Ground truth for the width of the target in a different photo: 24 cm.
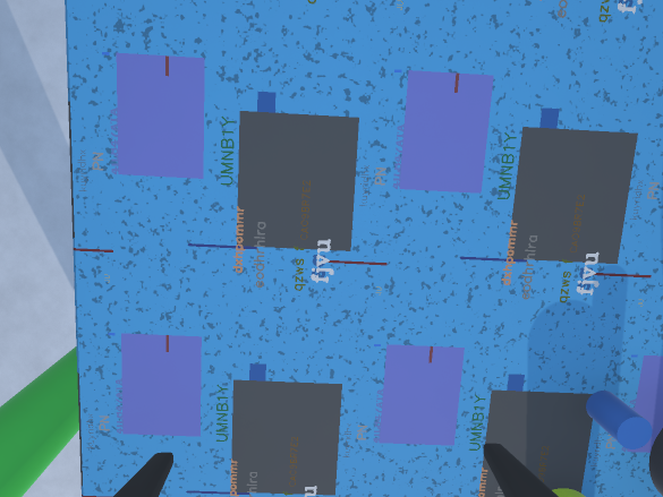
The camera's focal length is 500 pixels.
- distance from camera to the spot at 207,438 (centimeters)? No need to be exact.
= 30
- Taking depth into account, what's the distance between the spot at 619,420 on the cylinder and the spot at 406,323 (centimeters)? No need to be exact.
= 12
